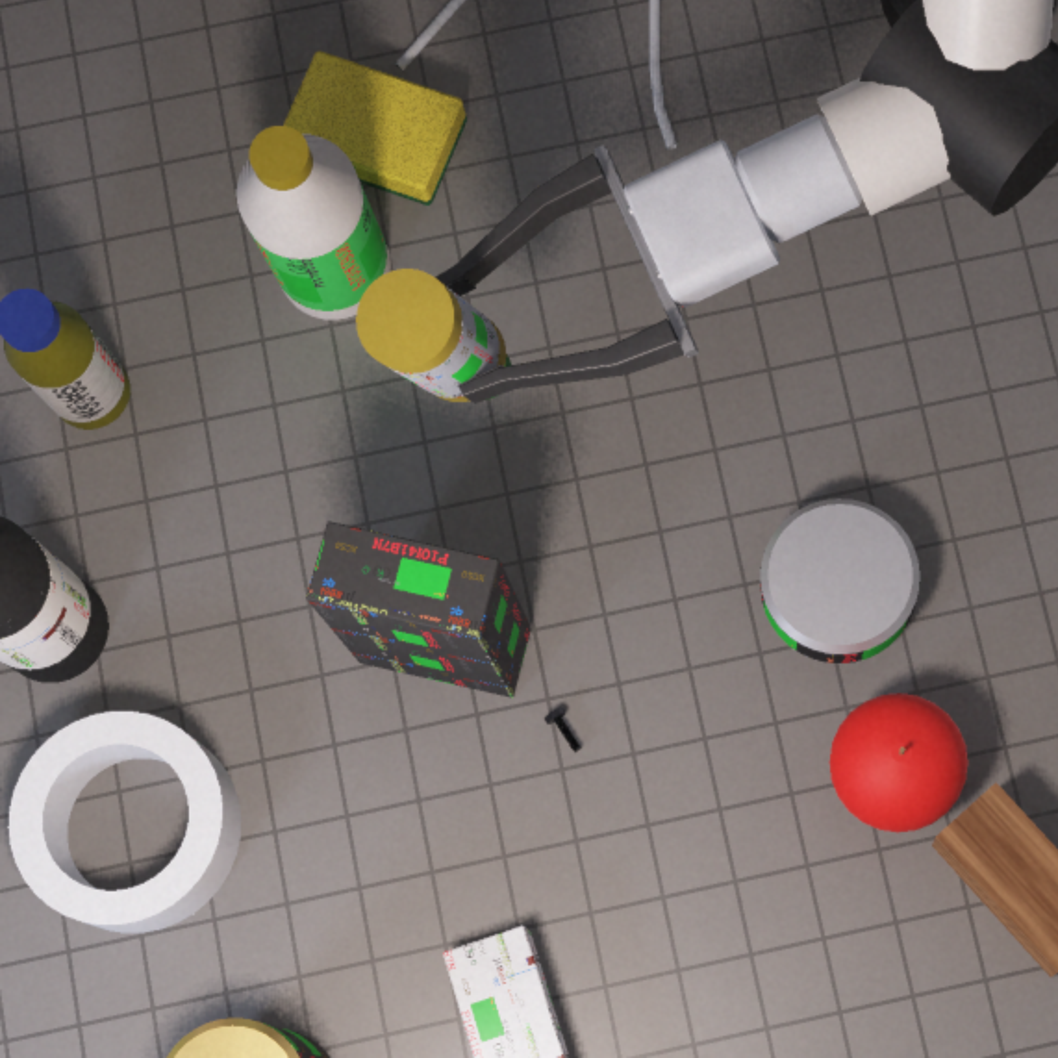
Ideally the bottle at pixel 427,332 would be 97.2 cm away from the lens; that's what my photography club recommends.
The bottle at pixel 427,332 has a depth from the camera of 113.6 cm.
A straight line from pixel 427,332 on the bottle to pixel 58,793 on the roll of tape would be 37 cm long.
